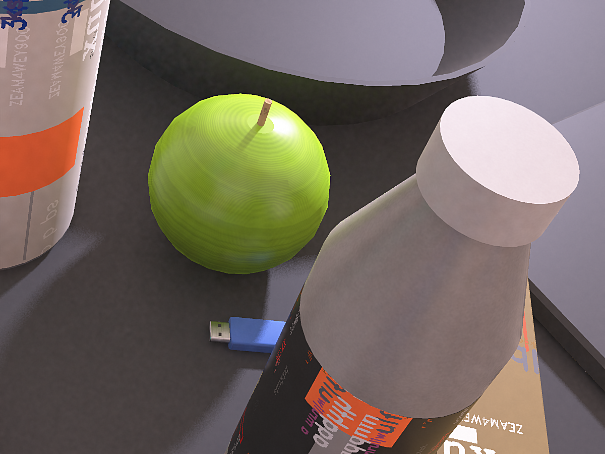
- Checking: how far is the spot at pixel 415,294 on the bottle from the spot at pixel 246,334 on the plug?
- Roughly 0.138 m.
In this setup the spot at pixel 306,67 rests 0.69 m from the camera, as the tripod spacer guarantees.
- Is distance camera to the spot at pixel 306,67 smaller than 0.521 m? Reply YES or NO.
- NO.
